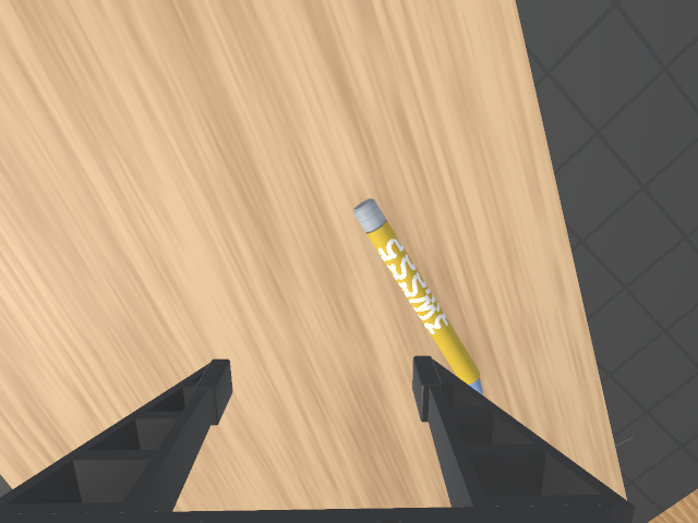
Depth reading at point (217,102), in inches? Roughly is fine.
7
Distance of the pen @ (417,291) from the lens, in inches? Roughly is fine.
8
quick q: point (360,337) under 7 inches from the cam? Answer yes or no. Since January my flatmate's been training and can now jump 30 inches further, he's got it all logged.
no
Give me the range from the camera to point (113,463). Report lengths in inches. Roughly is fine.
4
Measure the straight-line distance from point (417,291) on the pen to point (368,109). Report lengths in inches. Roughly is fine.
3
